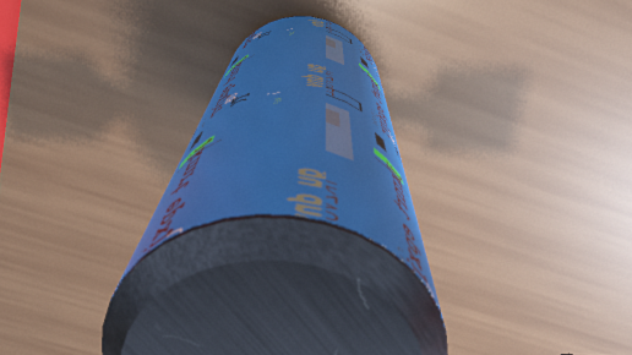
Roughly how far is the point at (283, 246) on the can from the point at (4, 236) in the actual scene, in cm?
About 19.9 cm apart.

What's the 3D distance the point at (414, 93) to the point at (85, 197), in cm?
My estimate is 13 cm.

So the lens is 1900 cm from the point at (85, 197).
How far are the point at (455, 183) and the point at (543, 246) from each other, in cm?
The distance is about 4.7 cm.

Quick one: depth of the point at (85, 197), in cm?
That 1900 cm doesn't fit this picture. I'd estimate 22.8 cm.

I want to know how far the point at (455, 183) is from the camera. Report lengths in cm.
The point at (455, 183) sits about 22.2 cm away.

